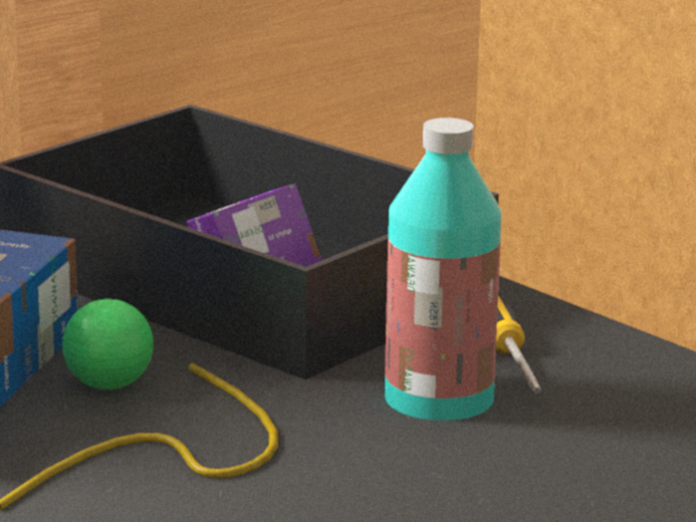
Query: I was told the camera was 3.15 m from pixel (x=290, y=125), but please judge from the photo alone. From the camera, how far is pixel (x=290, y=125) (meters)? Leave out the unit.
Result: 4.14
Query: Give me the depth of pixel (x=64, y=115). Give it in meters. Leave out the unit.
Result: 3.77
